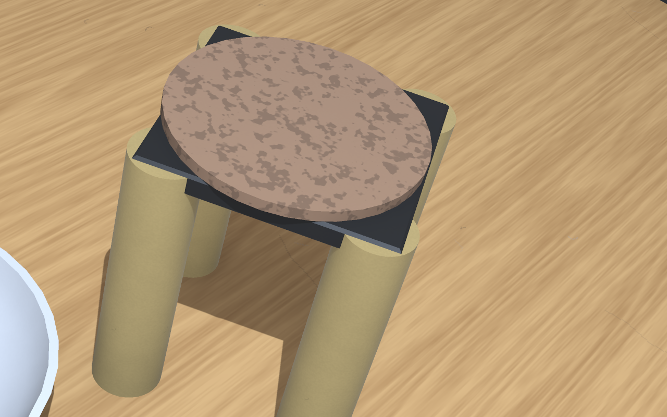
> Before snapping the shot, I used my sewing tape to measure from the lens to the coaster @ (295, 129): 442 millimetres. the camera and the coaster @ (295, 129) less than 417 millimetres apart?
No
